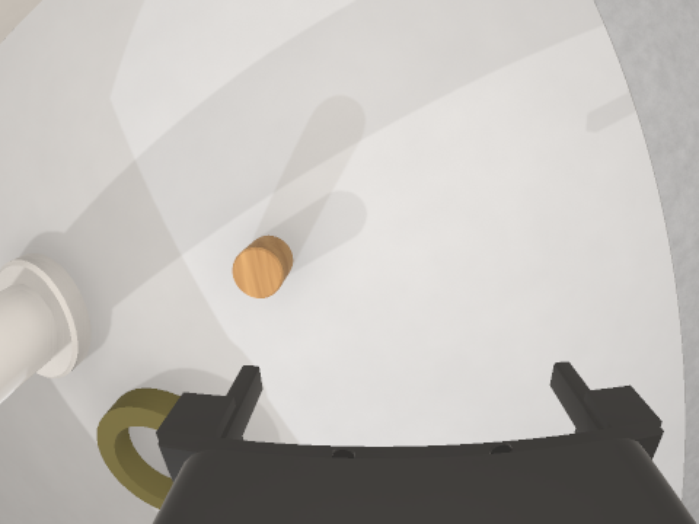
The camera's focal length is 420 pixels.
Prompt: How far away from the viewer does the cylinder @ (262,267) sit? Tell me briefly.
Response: Estimated at 202 mm.

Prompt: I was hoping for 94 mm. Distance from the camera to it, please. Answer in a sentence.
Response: That's 202 mm.

